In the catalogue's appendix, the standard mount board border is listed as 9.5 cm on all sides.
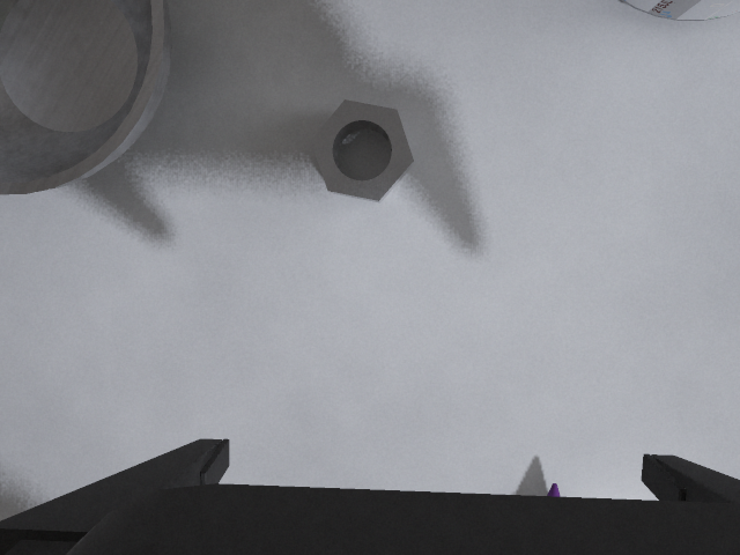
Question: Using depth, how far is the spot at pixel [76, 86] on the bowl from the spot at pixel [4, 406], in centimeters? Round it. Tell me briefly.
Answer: It comes to 11 cm.

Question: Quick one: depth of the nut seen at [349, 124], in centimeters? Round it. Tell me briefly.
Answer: Roughly 15 cm.

